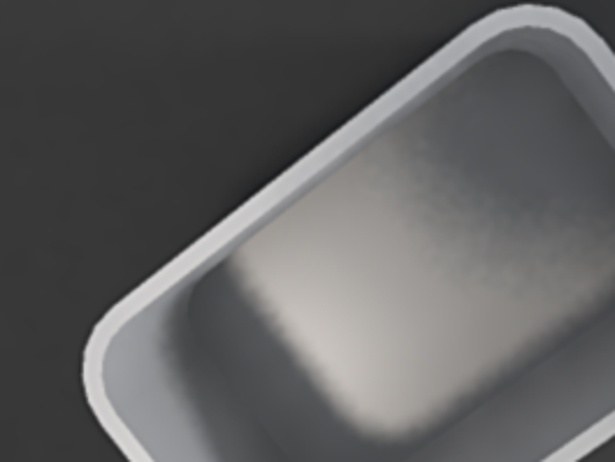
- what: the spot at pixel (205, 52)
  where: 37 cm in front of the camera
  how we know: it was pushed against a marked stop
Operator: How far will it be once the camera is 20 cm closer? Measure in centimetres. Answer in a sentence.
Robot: Going by the figure you gave, it's 17 cm.
